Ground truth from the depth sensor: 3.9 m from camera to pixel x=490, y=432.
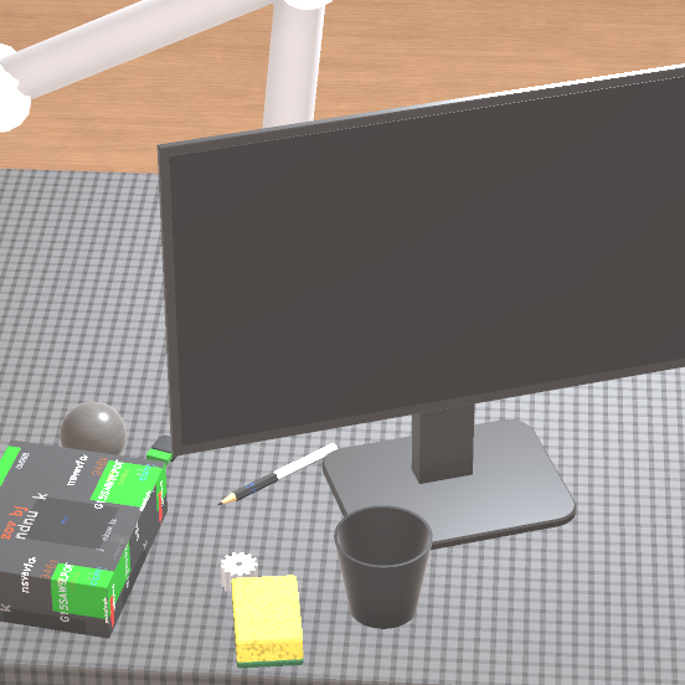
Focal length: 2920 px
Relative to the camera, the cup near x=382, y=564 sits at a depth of 3.6 m.
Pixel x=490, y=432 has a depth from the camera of 3.9 m.
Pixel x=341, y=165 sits 3.5 m from the camera.
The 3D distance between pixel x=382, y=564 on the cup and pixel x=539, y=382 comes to 0.3 m.
